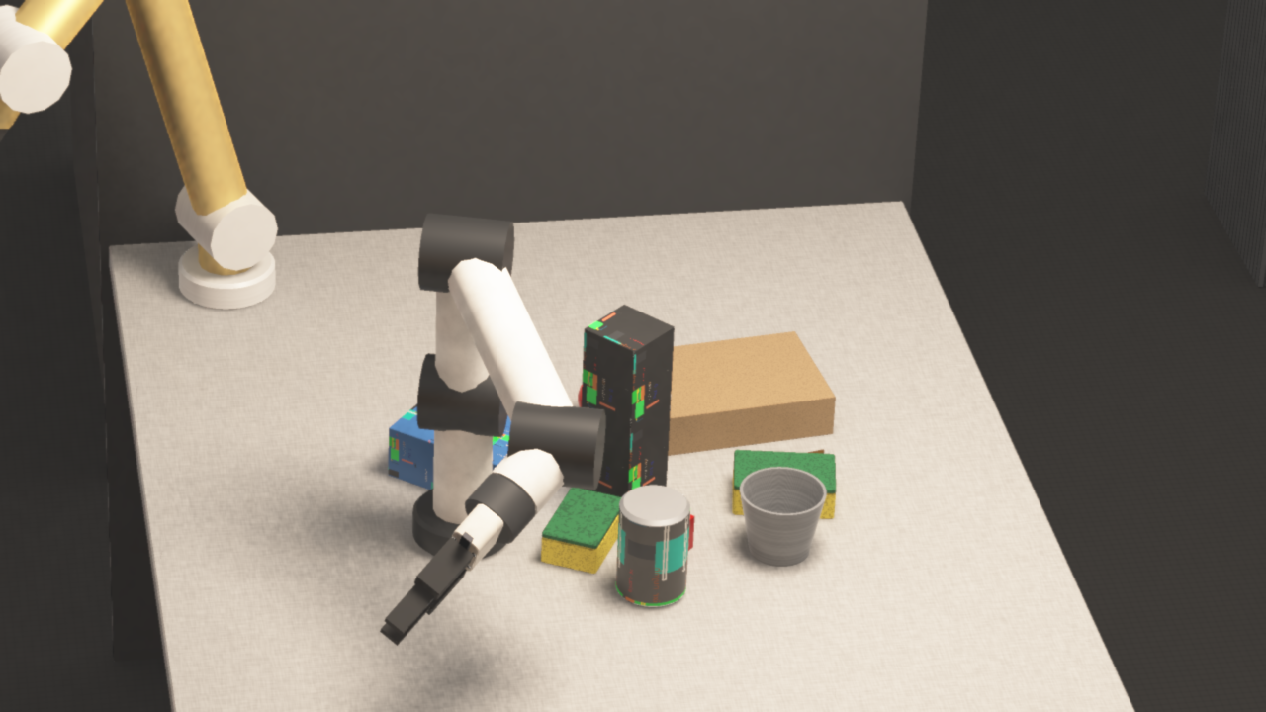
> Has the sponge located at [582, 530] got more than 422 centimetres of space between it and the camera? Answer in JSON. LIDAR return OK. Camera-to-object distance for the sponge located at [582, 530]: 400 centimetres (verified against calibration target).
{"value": false}
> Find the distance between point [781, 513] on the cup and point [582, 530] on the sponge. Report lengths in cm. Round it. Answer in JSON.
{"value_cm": 19}
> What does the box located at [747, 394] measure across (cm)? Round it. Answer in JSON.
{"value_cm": 16}
